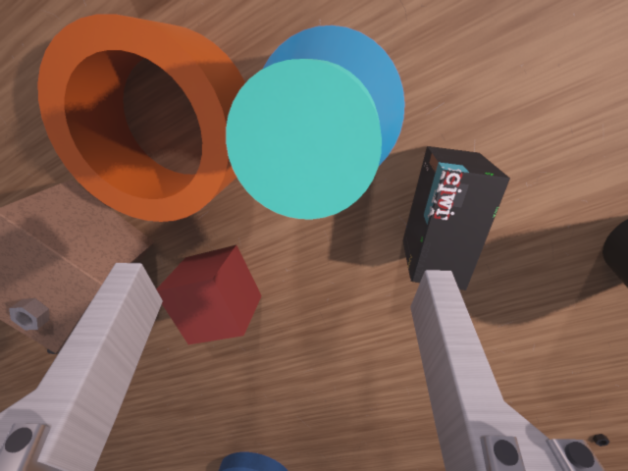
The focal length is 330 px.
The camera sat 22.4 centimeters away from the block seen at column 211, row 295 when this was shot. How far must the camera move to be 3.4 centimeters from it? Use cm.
19
